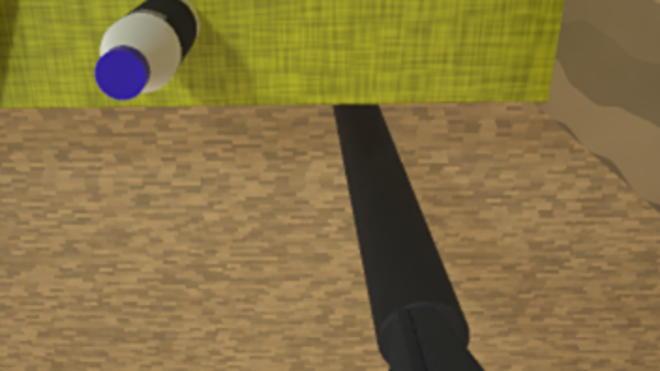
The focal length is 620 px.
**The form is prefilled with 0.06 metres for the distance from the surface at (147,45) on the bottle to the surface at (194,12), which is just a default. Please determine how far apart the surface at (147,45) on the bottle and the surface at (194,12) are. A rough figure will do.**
0.12 metres

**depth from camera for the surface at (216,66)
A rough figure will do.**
0.51 metres

